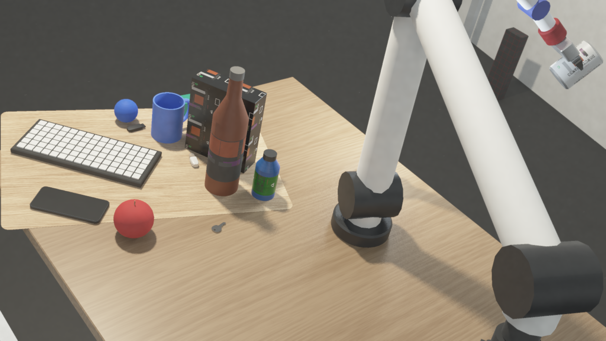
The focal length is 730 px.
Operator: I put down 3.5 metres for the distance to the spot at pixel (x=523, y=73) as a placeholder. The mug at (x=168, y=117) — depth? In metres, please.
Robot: 1.699
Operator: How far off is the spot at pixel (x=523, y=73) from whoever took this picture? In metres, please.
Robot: 4.308
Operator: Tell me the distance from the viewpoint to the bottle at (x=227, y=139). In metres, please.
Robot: 1.533
